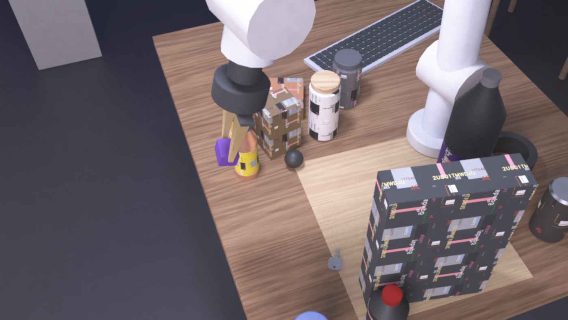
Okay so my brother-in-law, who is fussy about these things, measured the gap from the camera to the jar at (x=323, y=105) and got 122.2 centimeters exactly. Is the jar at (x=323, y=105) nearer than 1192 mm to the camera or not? Nope
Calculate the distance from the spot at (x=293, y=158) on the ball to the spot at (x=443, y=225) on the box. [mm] 449
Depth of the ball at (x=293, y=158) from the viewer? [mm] 1227
